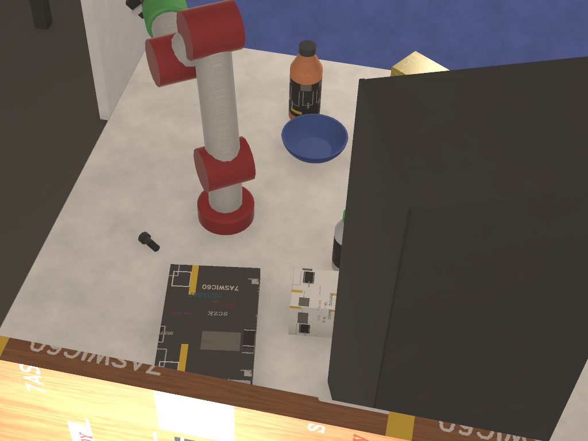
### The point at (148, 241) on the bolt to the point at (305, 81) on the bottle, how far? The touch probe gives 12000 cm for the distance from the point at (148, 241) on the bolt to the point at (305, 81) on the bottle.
Roughly 39.5 cm. The 12000 cm figure must have the wrong number or unit.

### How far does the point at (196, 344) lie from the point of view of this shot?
130.1 cm.

